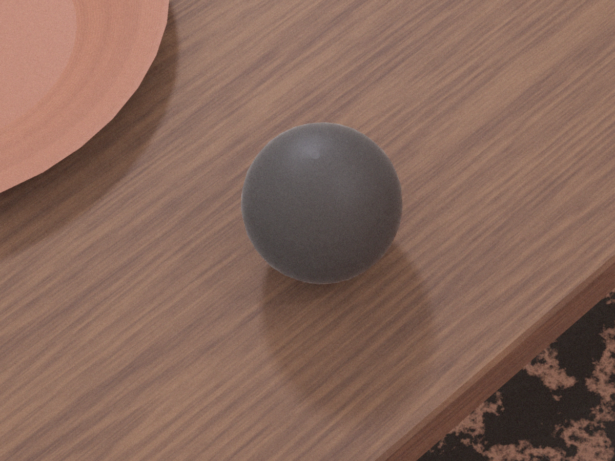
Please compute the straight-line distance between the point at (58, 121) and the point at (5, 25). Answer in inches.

Roughly 3.1 inches in a straight line.

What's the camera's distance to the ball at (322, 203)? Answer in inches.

20.6 inches or so.

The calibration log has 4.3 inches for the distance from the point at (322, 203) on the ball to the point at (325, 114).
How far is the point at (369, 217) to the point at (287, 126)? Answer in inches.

4.2 inches

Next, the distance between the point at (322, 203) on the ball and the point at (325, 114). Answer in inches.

Straight line: 4.3 inches.

